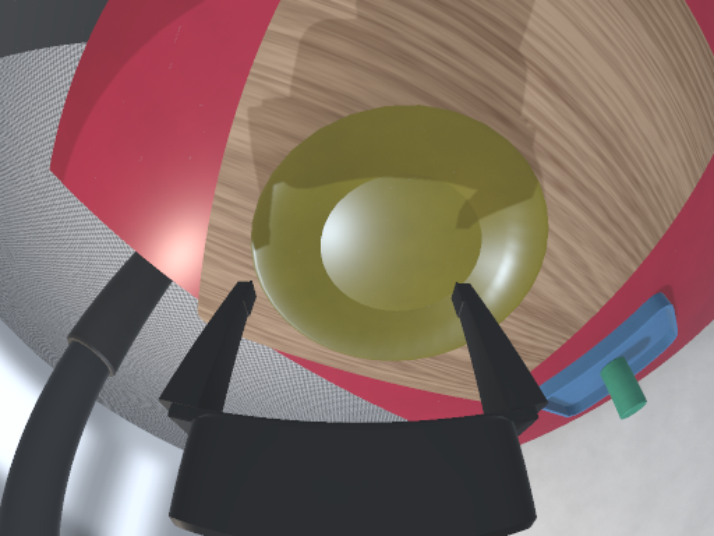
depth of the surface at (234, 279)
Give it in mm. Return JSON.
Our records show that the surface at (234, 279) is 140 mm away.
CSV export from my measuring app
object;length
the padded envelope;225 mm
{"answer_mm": 140}
